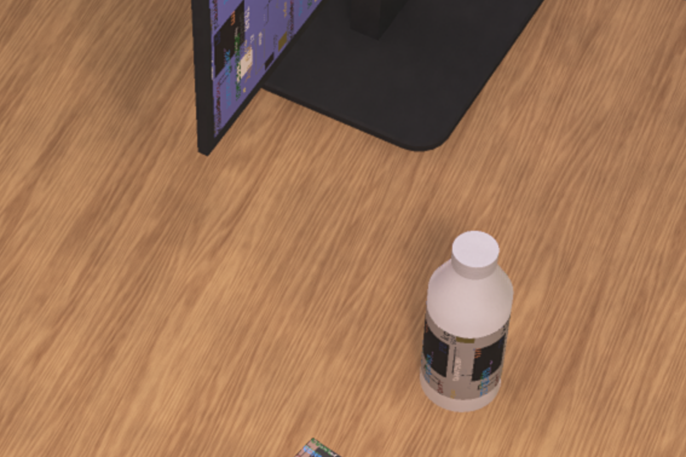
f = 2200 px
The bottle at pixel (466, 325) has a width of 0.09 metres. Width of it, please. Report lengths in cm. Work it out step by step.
Physical size ≈ 9.0 cm (as stated)
So the width is 9.0 cm.
